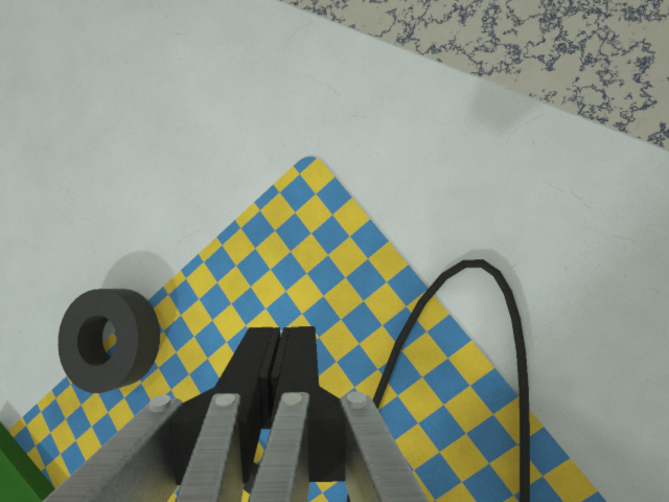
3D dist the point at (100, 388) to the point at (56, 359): 6.8 cm
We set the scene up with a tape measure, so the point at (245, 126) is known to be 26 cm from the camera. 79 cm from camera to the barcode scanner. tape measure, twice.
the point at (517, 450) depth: 19.4 cm
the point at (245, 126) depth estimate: 26 cm
